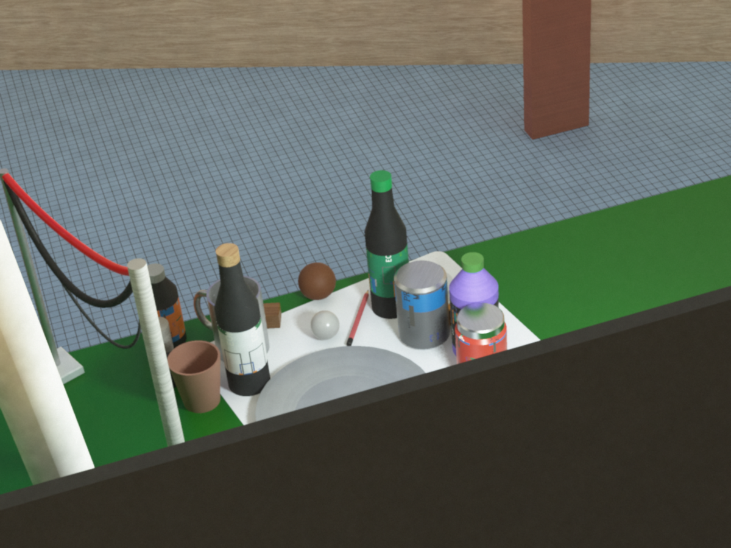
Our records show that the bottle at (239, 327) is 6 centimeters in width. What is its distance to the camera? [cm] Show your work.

True size ~ 6.0 cm (as stated)
Opposite edges: (217, 323), (260, 315)
Apparent size = sqrt((260 - 217)**2 + (323 - 315)**2) = 44 px
Focal length ~ 1430 px
Distance = focal length * true size / apparent size = 1430 * 6.0 / 44 = 195.0 cm
